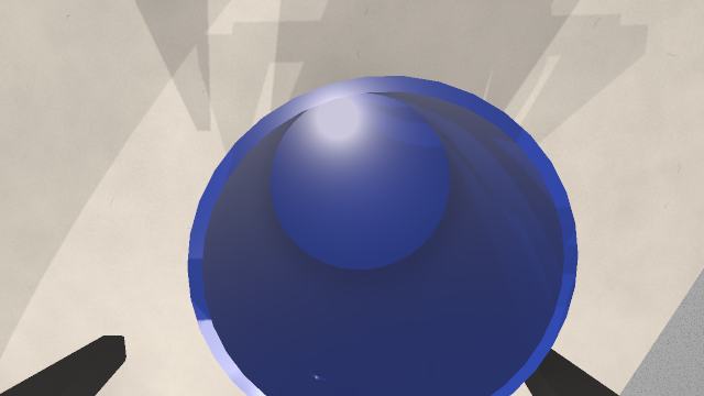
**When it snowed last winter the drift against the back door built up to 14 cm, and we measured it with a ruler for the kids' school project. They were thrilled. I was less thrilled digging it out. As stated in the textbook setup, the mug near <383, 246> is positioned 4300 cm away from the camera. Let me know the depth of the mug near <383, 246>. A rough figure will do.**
I think there's been a mix-up: it looks like 20 cm, not 4300 cm.

